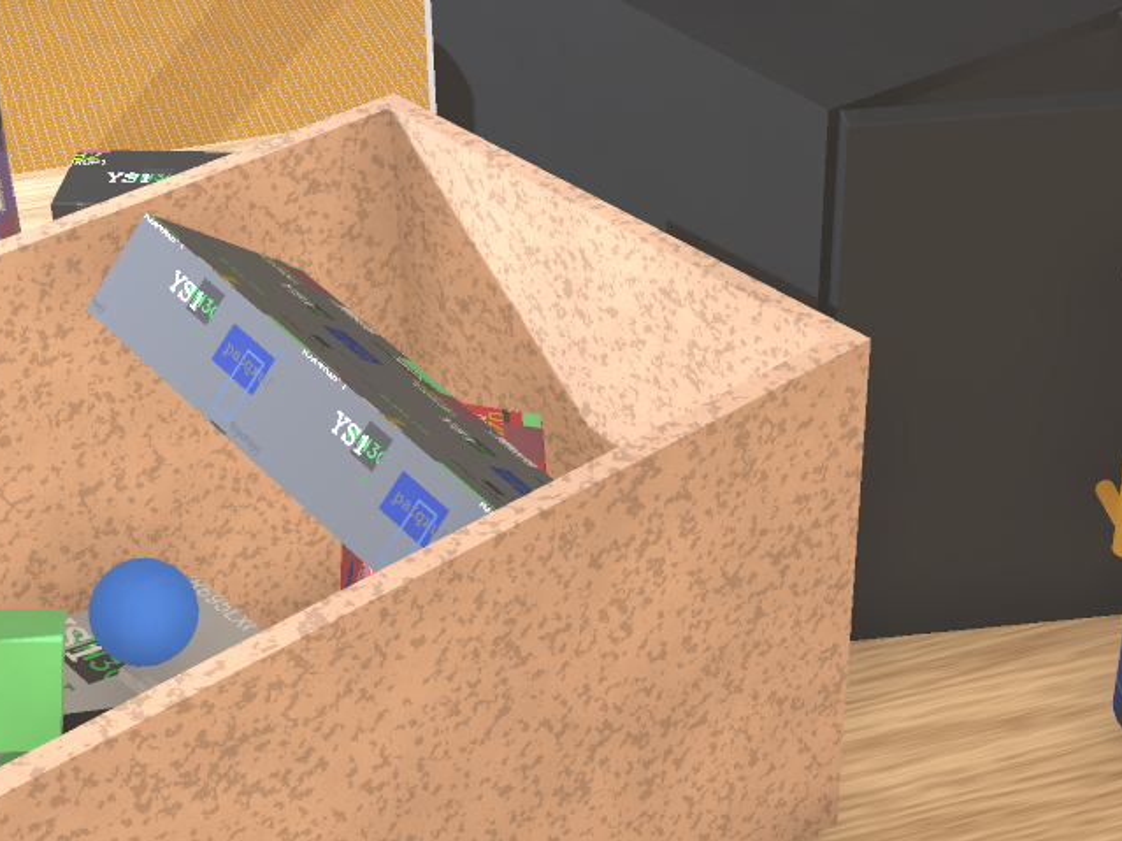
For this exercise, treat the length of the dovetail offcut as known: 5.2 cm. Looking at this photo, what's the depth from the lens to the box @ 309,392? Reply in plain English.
The box @ 309,392 is at a depth of 75.2 cm.
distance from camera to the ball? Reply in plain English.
Measured from the camera, the ball is 81.5 cm away.
